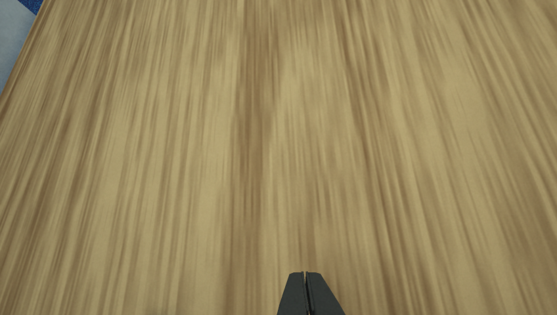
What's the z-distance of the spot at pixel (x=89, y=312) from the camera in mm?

175 millimetres

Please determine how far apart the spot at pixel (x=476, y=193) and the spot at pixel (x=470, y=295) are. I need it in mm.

58 millimetres

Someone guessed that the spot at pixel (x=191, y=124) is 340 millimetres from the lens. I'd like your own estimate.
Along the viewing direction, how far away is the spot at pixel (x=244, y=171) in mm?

192 millimetres

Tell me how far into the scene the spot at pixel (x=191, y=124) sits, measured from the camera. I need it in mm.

218 millimetres

